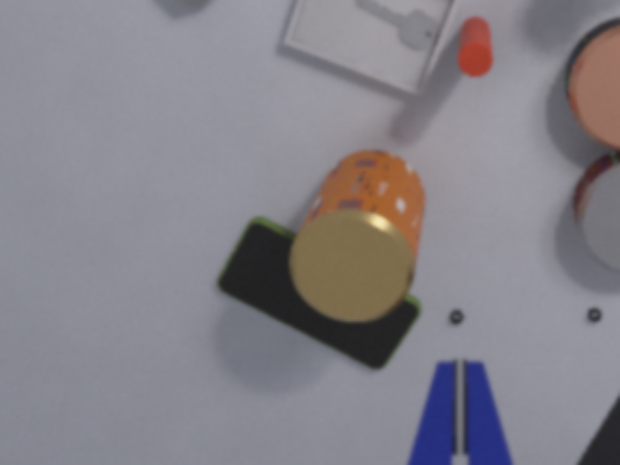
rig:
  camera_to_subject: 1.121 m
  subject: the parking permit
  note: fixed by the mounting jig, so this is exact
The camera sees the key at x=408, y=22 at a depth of 0.498 m.
